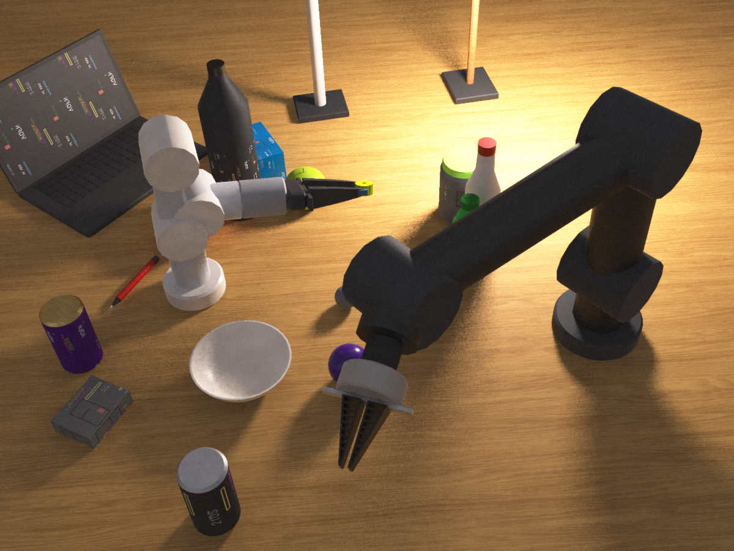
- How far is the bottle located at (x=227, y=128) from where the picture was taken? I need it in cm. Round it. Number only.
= 138
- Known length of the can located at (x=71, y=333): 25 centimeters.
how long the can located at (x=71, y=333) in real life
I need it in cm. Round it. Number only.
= 25
